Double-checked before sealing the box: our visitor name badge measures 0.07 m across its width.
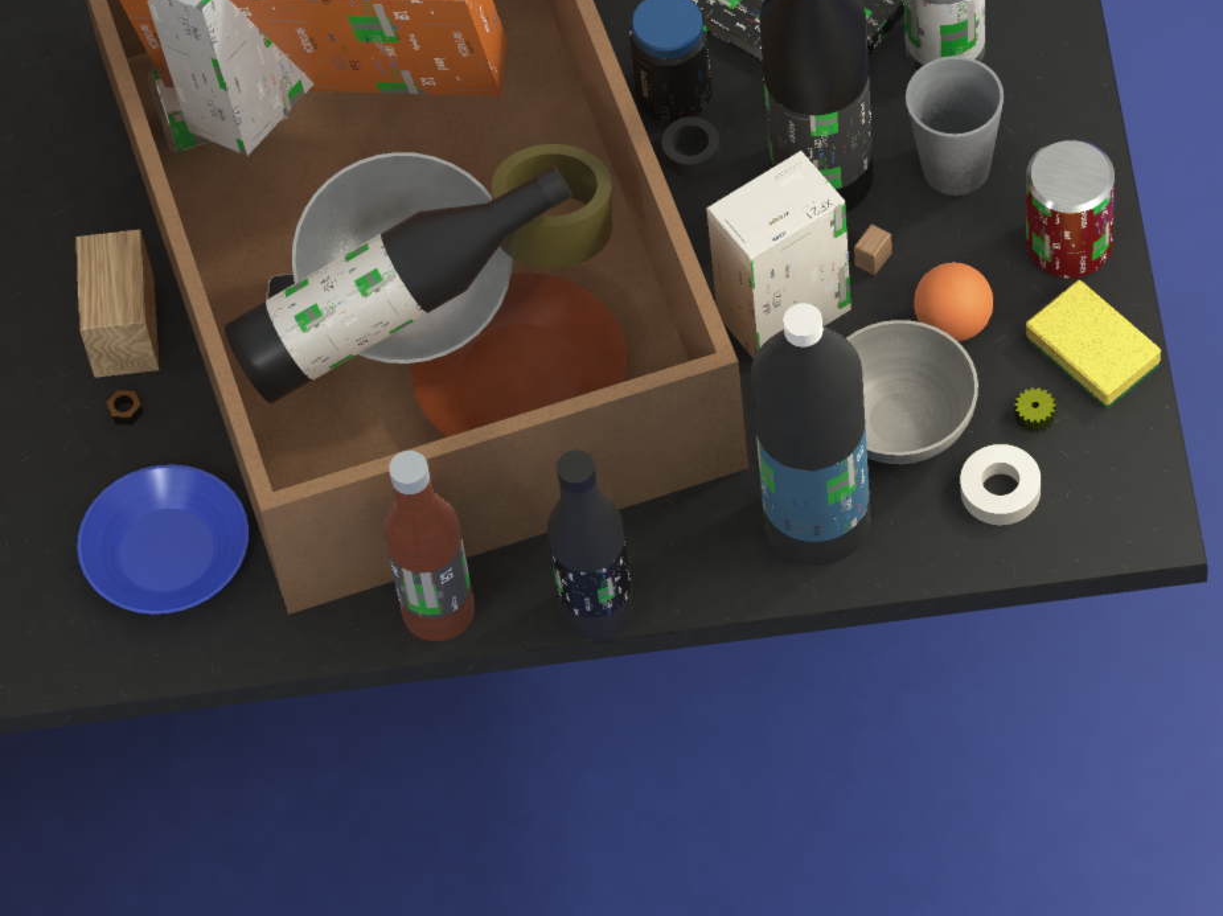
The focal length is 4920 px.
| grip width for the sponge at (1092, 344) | 0.07 m |
